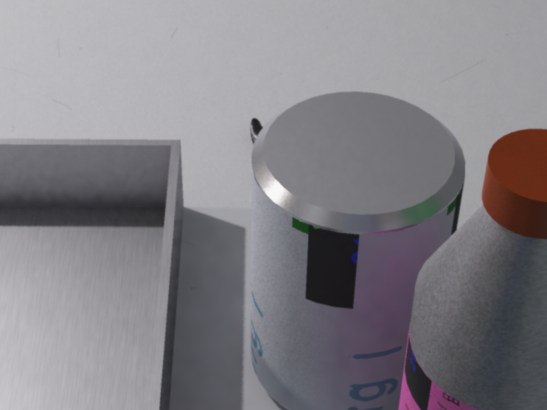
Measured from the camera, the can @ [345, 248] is 16.1 inches away.
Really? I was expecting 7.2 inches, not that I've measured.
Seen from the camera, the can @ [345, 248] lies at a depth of 16.1 inches.
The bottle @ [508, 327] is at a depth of 13.4 inches.
